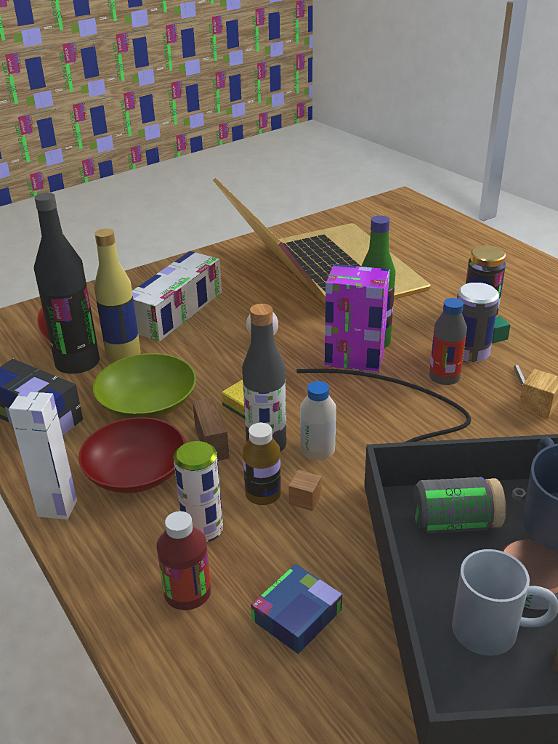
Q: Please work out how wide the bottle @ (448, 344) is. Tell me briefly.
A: Somewhere near 4.8cm.
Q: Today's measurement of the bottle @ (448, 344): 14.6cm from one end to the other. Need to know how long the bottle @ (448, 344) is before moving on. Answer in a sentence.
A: That's given as 14.6cm.
